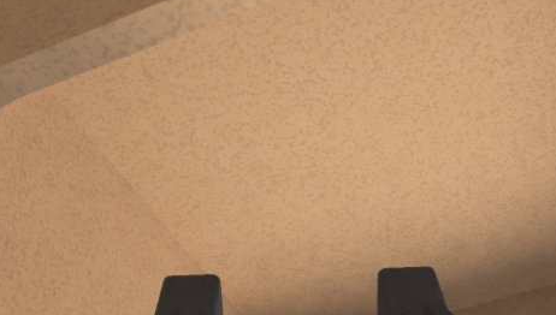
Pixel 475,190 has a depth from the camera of 0.27 meters.
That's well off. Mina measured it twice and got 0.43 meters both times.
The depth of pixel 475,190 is 0.43 meters.
